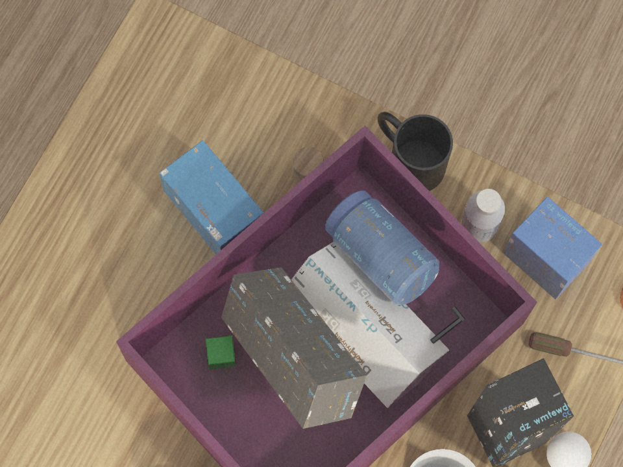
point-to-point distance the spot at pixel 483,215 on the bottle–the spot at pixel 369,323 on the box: 0.2 meters
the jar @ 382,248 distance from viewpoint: 1.9 meters
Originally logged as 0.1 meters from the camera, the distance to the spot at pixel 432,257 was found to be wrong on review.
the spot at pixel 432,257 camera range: 1.9 meters
